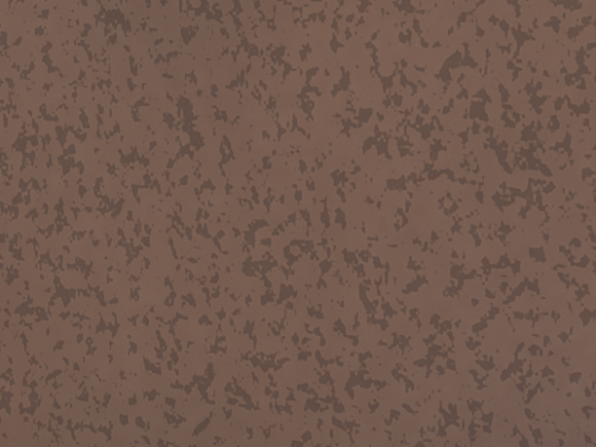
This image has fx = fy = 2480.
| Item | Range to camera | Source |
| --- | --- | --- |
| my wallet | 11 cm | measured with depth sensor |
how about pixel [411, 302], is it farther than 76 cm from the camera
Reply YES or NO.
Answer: NO.
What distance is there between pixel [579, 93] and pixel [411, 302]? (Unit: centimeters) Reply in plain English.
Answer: About 6.9 cm apart.
